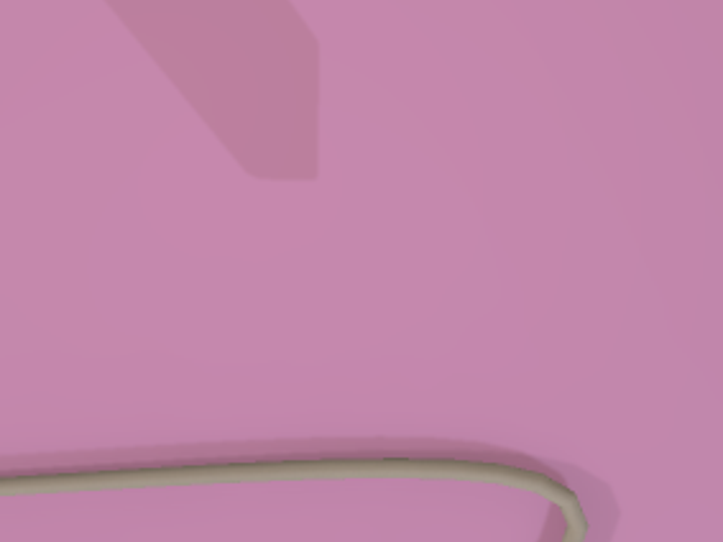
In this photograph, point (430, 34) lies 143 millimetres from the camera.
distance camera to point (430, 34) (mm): 143
